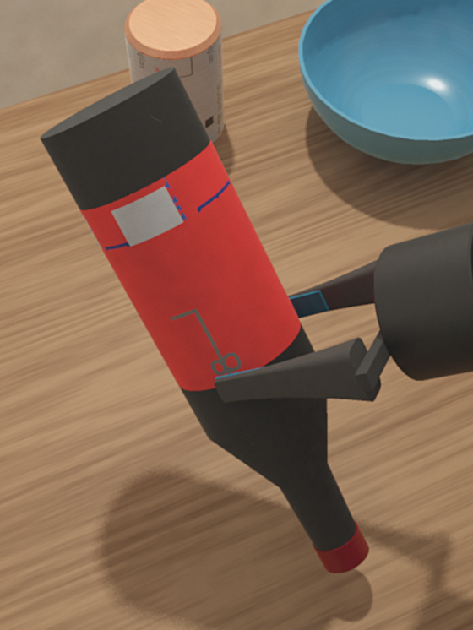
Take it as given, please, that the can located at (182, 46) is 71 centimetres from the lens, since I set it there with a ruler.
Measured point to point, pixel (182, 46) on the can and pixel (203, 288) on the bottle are 30 centimetres apart.
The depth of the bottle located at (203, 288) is 47 centimetres.
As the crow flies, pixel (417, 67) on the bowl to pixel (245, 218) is 42 centimetres.
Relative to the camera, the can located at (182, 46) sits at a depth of 71 centimetres.
